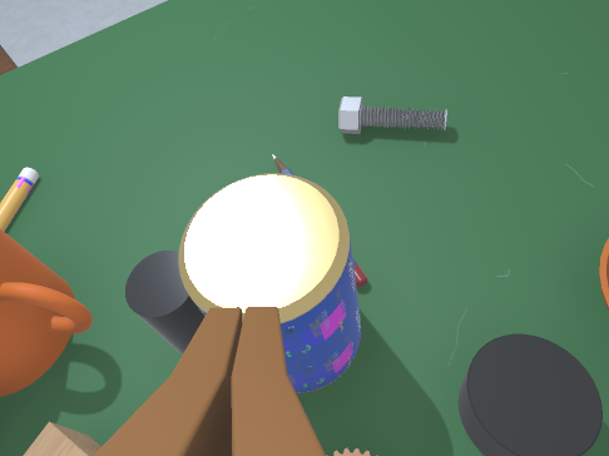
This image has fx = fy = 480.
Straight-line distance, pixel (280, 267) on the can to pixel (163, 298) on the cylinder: 2.7 inches.
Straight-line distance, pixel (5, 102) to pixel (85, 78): 3.3 inches.
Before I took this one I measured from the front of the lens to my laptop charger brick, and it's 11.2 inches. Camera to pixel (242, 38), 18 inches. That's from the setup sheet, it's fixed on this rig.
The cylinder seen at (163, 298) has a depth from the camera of 8.9 inches.
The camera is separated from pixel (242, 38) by 18 inches.
